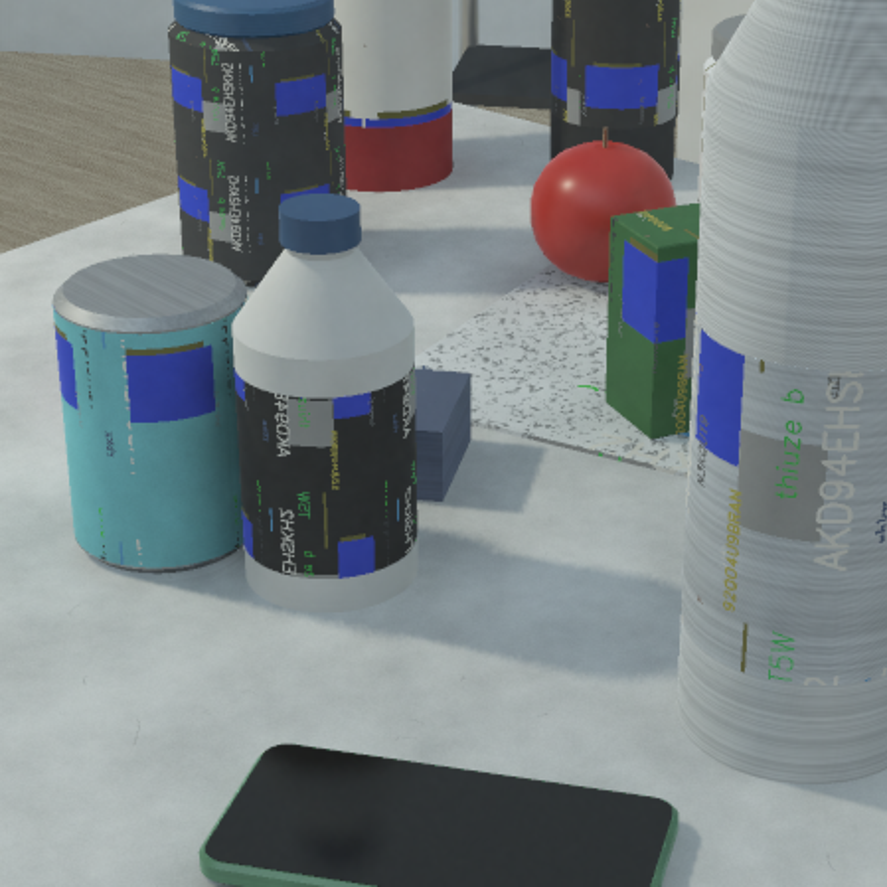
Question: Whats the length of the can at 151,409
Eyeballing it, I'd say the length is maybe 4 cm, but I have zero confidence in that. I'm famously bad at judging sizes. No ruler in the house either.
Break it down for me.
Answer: Distance ≈ 83.1 cm
Edges: (150, 255), (150, 571)
Size in pixels = 571 - 255 = 316 px
Focal length ≈ 2100 px
True size = distance * size in pixels / focal length = 83.1 * 316 / 2100 = 12.5 cm
